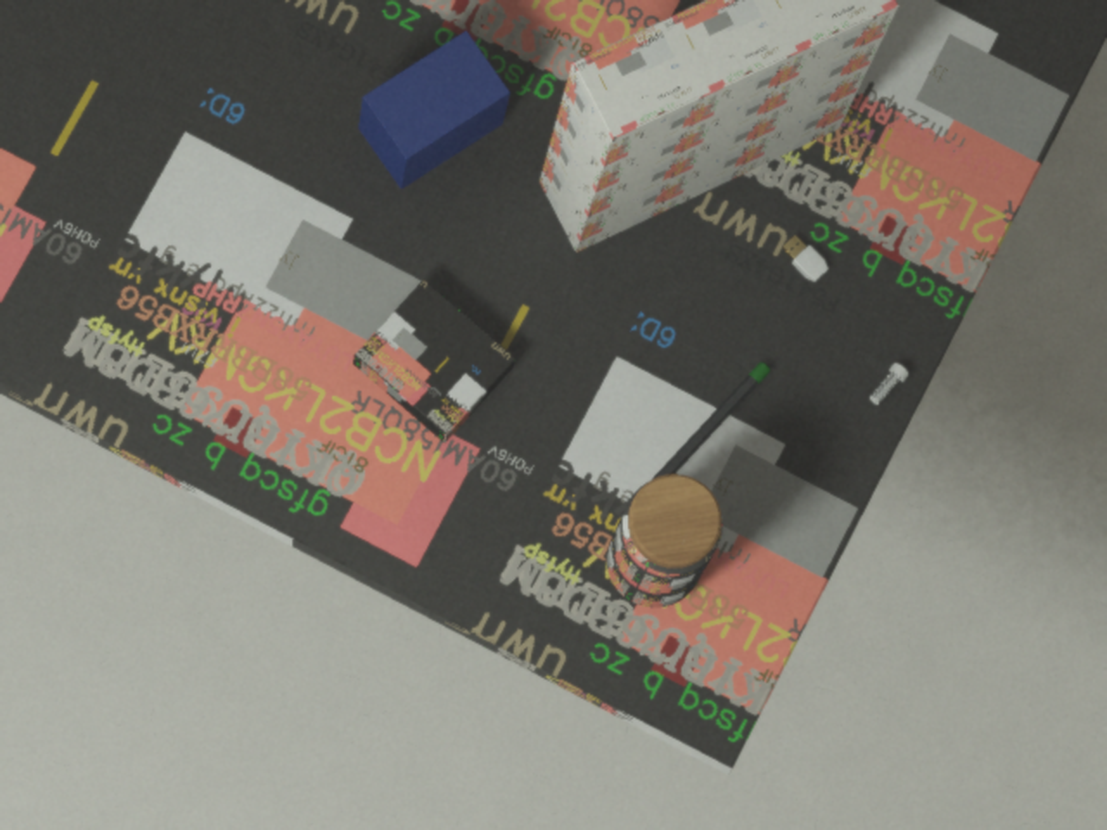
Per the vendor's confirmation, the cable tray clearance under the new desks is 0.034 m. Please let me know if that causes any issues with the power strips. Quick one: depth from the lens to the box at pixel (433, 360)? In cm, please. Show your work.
True size ≈ 8.4 cm
Opposite edges: (386, 320), (482, 402)
Size in the image = √((482 - 386)² + (402 - 320)²) = 126 px
Focal length ≈ 4750 px
Depth = focal length · true size / size in the image = 4750 · 8.4 / 126 = 316.7 cm
